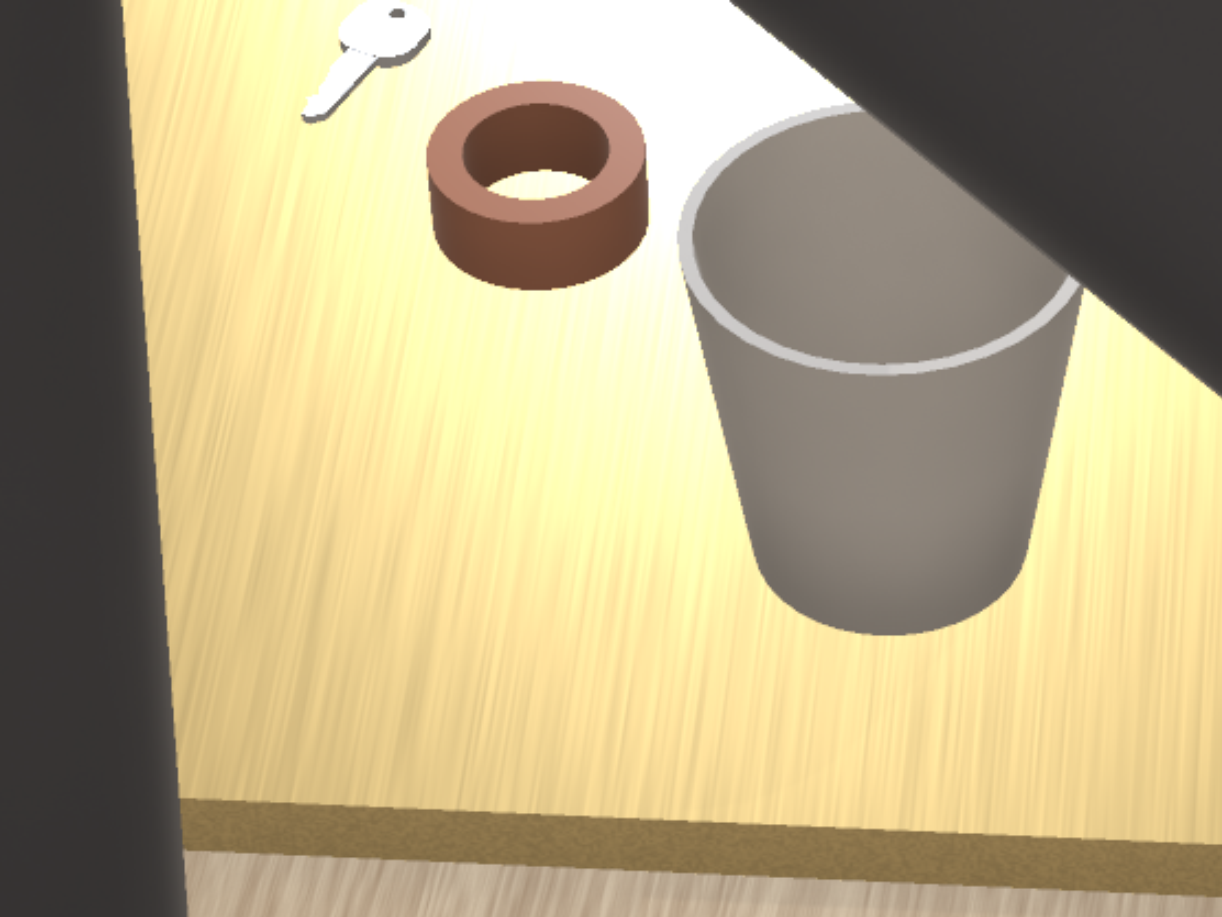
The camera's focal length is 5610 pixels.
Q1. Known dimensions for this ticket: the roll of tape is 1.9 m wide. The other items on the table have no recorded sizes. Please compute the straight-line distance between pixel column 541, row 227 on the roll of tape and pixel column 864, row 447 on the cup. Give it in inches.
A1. approx. 5.6 in

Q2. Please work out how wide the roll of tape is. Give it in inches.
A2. That 1.9 m doesn't fit this picture. I'd estimate 1.9 in.

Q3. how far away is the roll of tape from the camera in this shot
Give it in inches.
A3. approx. 47.2 in

